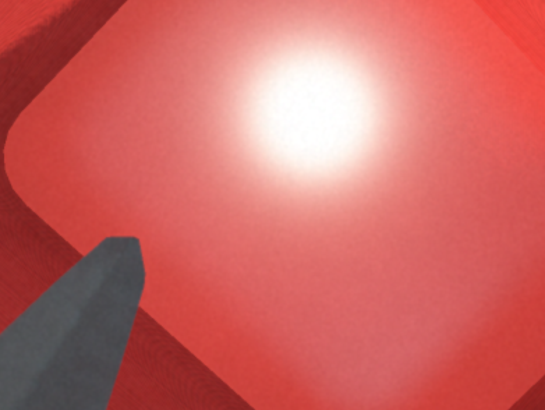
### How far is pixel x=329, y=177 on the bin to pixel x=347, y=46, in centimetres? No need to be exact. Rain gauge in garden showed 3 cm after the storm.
5

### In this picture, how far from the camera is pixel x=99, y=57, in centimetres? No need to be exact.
21

